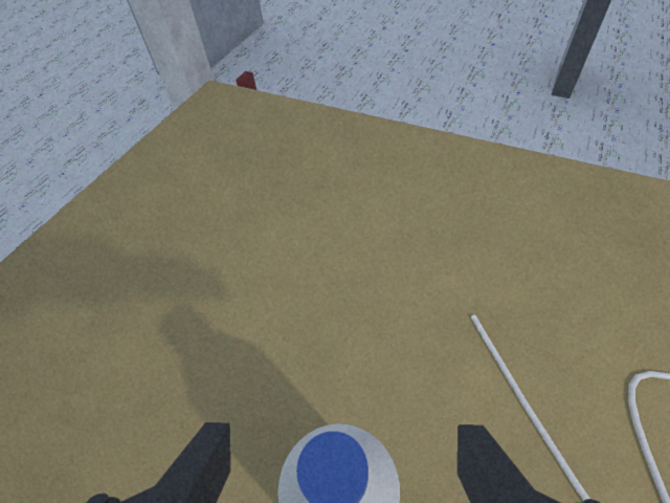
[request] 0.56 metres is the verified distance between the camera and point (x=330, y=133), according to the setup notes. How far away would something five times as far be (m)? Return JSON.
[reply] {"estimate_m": 2.8}
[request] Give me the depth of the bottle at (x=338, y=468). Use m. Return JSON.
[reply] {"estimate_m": 0.17}
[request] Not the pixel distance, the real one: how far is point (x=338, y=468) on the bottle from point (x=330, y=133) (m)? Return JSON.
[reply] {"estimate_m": 0.46}
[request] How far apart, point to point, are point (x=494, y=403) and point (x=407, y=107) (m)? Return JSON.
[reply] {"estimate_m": 1.82}
